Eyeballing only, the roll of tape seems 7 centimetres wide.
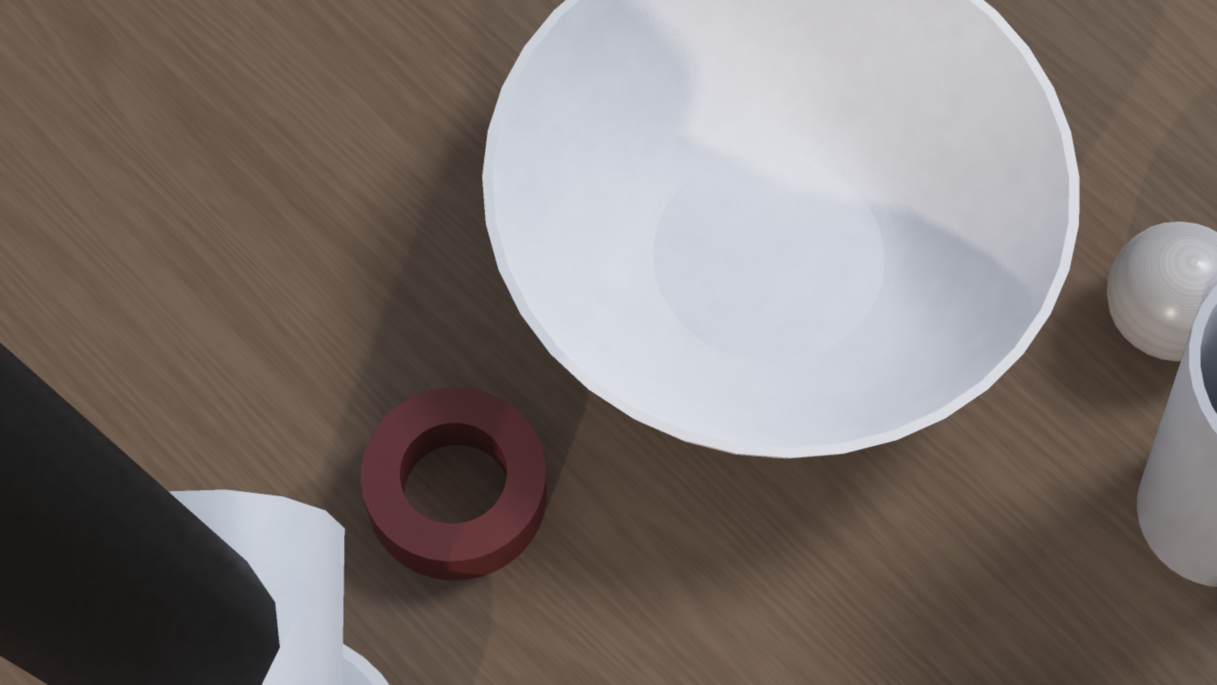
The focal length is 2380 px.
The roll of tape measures 5 centimetres across.
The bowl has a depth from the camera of 76 centimetres.
